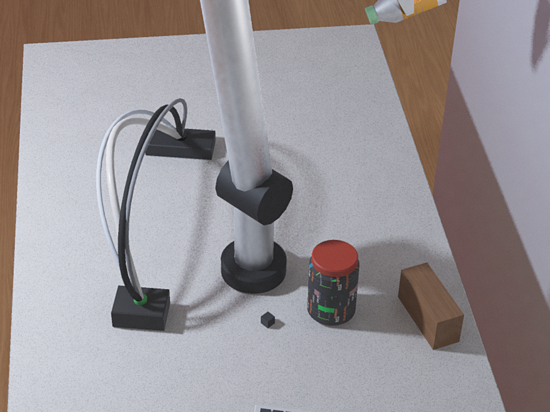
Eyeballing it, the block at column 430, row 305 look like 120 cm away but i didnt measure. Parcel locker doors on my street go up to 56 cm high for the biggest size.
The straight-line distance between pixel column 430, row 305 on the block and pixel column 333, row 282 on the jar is 16 cm.
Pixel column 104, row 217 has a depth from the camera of 195 cm.
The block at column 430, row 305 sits 193 cm from the camera.
